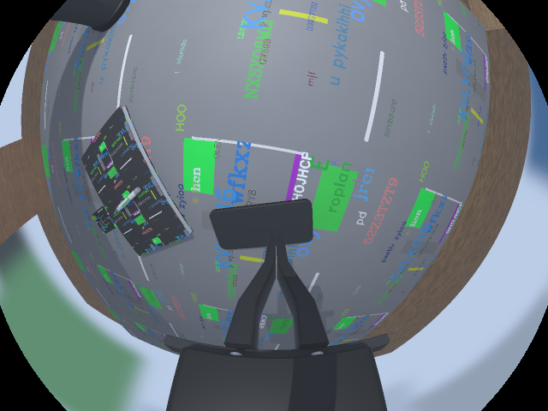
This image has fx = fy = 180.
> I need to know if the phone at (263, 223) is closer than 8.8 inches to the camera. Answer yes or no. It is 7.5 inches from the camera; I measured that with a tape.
yes
